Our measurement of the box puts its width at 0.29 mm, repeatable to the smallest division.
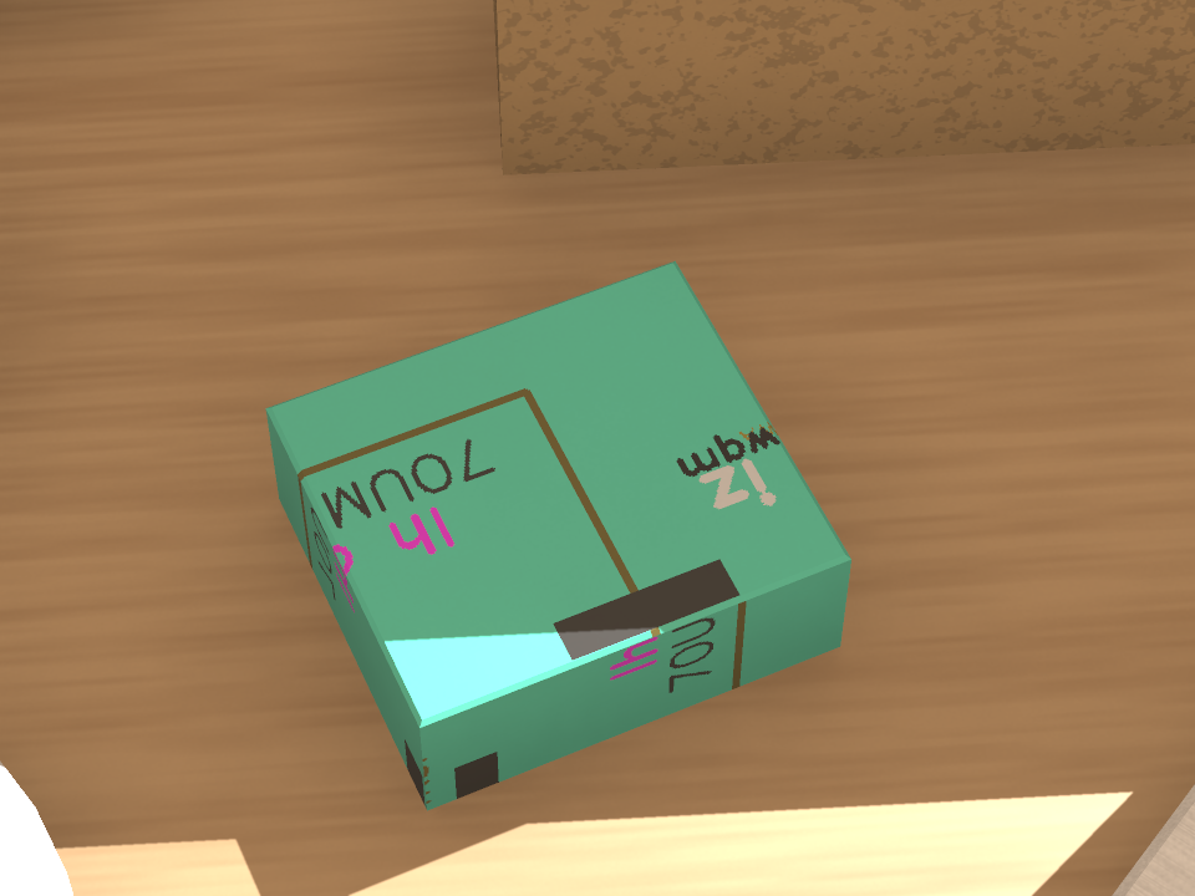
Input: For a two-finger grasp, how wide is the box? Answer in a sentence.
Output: About 81 mm, going by the photo. Is 0.29 mm a typo?
